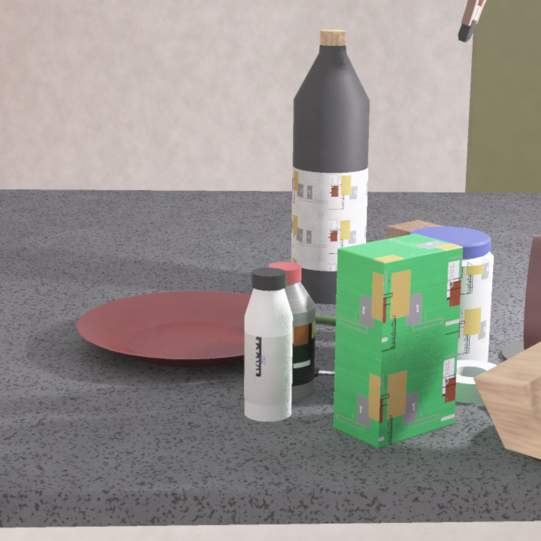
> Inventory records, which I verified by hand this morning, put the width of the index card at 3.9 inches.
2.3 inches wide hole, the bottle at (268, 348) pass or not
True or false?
true
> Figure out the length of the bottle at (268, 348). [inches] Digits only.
5.3
